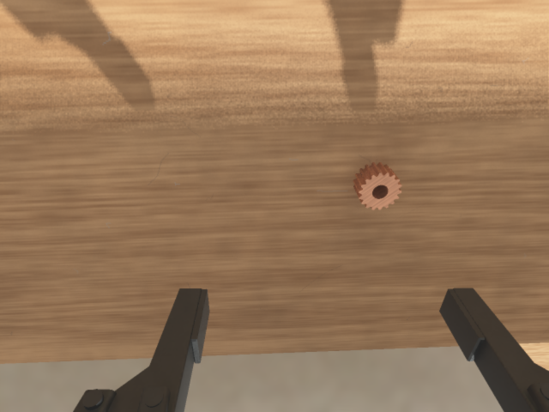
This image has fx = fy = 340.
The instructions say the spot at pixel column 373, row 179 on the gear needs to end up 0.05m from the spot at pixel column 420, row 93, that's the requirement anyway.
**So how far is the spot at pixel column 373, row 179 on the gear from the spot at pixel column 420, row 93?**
About 0.046m apart.

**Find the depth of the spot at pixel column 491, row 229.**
The spot at pixel column 491, row 229 sits about 0.207m away.

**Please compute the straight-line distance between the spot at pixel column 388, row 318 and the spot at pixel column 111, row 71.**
0.233m

